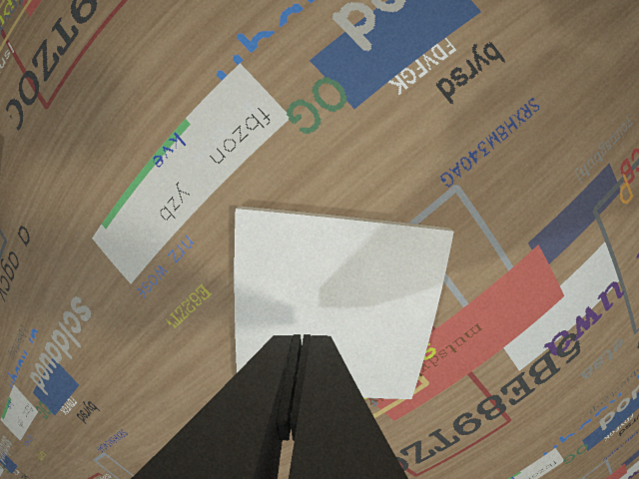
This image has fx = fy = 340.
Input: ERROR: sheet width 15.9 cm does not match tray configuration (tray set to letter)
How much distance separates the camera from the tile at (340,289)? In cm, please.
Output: Depth: 11 cm.
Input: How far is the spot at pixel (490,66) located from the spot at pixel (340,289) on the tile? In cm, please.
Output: Looks like 8.9 cm.
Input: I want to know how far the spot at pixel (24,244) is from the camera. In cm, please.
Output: That's 11.9 cm.
